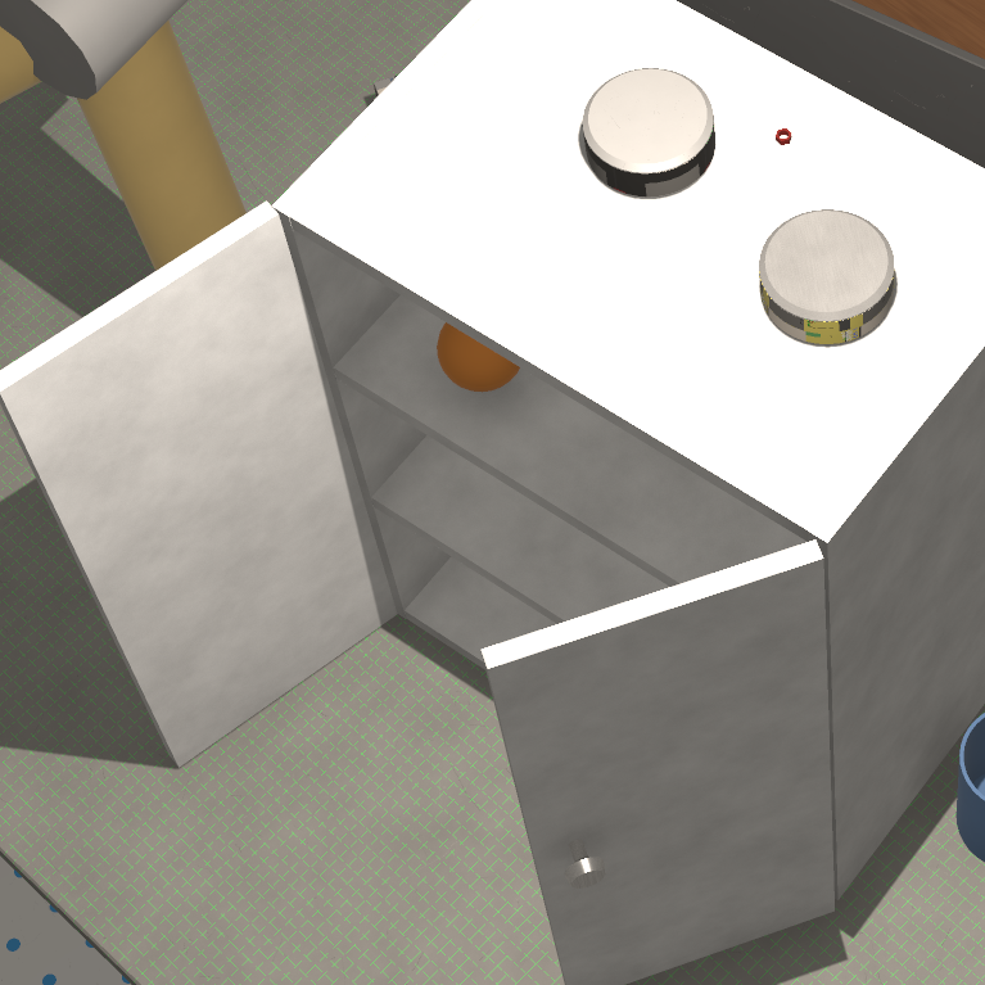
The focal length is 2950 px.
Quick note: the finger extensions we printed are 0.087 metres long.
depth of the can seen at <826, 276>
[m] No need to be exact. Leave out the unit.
1.8
